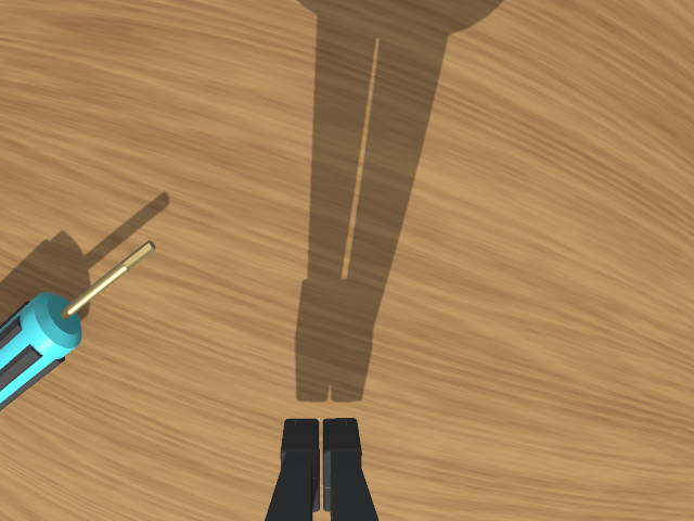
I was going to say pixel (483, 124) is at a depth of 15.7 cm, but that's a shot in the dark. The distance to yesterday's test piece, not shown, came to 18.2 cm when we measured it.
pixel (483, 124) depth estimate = 12.9 cm.
